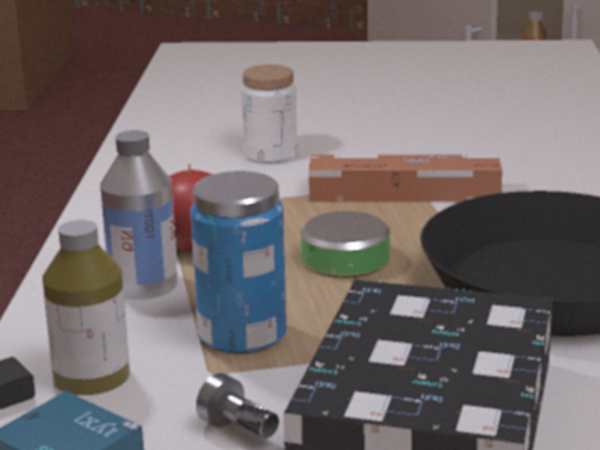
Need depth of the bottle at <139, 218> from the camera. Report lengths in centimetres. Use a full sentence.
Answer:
The bottle at <139, 218> has a depth from the camera of 111.2 centimetres.
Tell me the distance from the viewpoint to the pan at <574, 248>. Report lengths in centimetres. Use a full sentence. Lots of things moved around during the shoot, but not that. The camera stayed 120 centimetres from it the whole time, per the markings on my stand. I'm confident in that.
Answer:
The z-distance from the camera to the pan at <574, 248> is 120 centimetres.
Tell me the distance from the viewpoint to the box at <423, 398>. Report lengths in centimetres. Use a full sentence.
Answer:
The depth of the box at <423, 398> is 85.7 centimetres.
